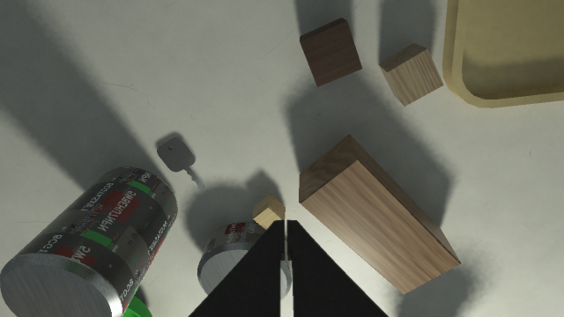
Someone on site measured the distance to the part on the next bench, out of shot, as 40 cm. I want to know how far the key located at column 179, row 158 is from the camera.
Around 26.5 cm.

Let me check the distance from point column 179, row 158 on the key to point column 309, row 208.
Estimated: 11.6 cm.

